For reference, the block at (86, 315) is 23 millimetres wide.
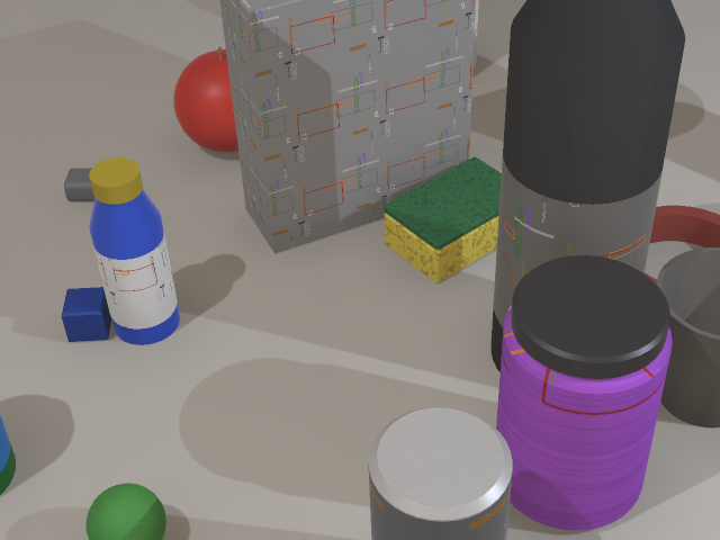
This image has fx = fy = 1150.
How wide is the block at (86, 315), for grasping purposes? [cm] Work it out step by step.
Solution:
Physical span ≈ 2.3 cm (as stated)
No estimate is needed, so the answer is 2.3 cm.
